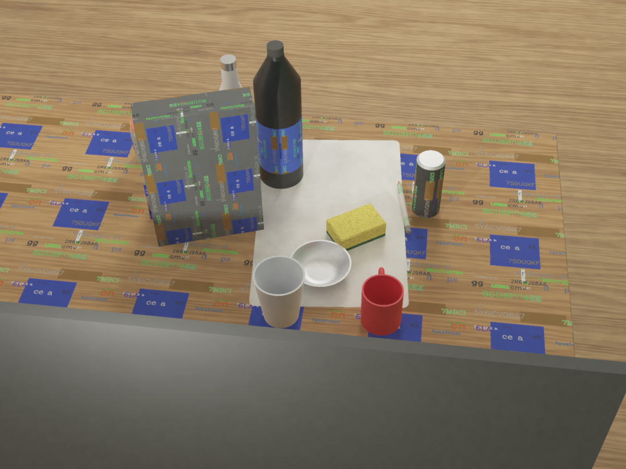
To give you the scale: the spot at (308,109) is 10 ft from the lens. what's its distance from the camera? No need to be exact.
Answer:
10 ft
